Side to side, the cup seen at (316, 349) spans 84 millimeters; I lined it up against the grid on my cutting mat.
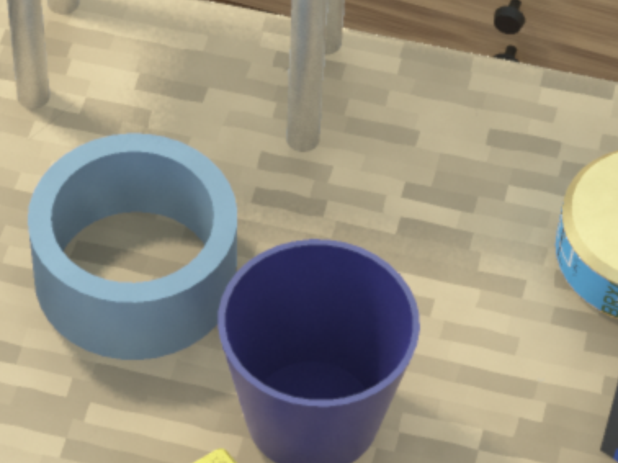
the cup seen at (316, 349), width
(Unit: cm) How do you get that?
Actual span = 8.4 cm, as given
So the width is 8.4 cm.
